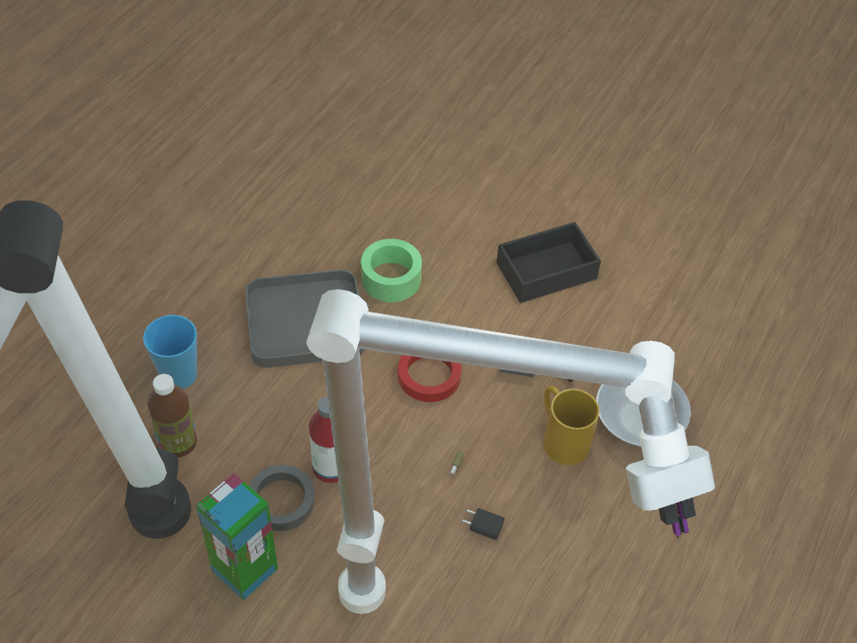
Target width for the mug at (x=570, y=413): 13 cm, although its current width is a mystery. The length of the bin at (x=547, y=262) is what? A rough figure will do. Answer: About 17 cm.
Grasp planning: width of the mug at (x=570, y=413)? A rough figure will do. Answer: 7 cm wide.
